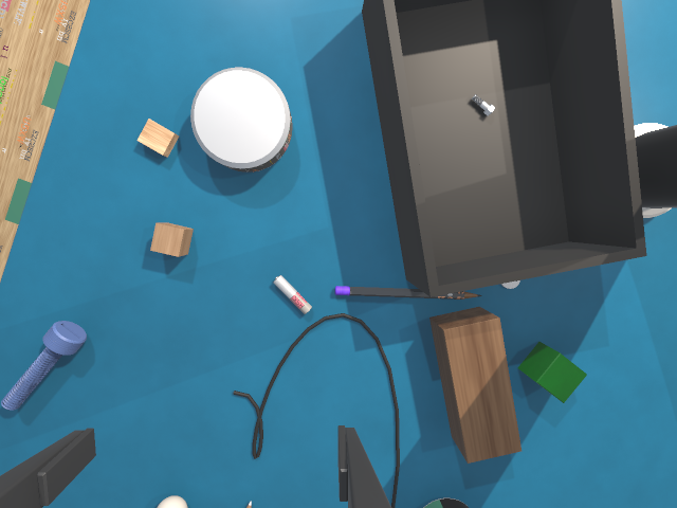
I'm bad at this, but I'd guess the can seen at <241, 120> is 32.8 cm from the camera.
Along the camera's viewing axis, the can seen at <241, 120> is 32.4 cm out.
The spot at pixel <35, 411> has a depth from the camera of 37.5 cm.
